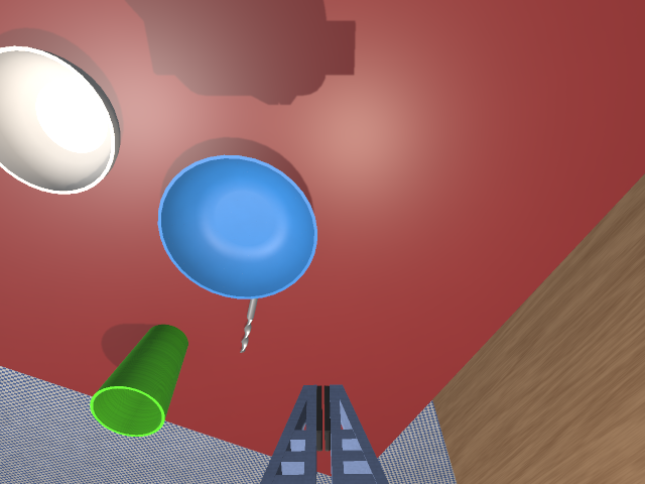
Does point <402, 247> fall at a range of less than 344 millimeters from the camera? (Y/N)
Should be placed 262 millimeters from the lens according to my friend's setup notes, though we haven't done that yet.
N

